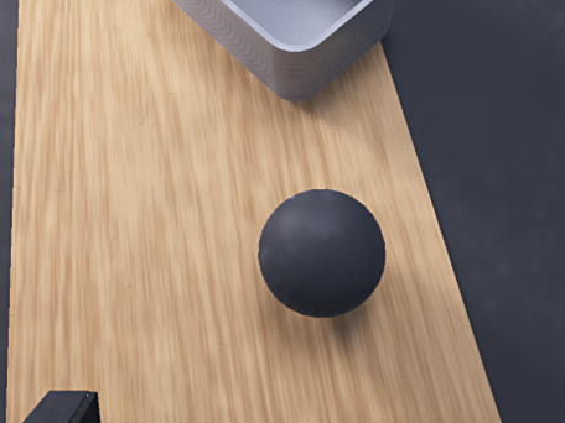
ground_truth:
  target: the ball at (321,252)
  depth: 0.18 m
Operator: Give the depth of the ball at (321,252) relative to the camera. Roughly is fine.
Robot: It's 0.18 m away.
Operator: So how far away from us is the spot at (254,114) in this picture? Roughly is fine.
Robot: 0.26 m.
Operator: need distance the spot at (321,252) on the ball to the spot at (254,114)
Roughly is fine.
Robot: I get 0.11 m.
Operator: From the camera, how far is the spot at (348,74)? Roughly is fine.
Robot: That's 0.27 m.
